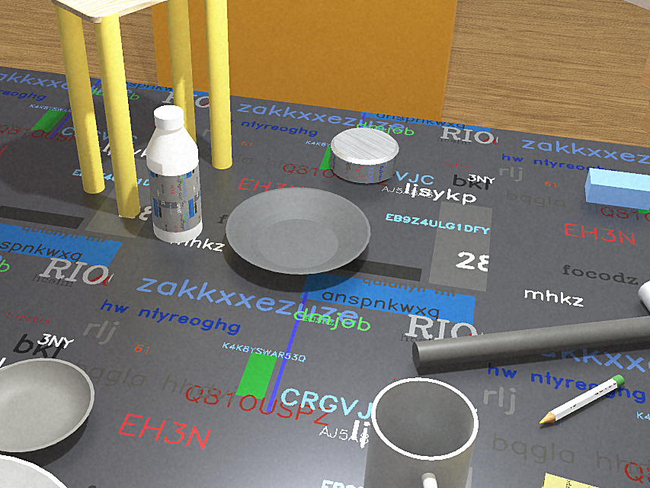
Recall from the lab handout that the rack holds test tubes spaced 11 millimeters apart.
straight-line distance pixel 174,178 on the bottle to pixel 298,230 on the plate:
157 millimeters
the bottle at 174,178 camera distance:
926 millimeters
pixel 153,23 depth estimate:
2402 millimeters
